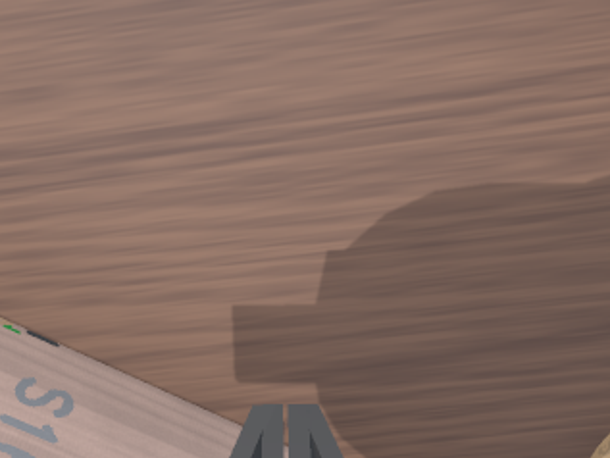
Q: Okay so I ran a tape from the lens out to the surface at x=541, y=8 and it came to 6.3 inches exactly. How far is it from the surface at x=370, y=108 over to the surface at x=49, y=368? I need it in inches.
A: 3.7
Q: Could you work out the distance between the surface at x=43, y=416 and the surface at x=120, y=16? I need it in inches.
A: 3.3
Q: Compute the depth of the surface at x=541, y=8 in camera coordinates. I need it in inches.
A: 6.3
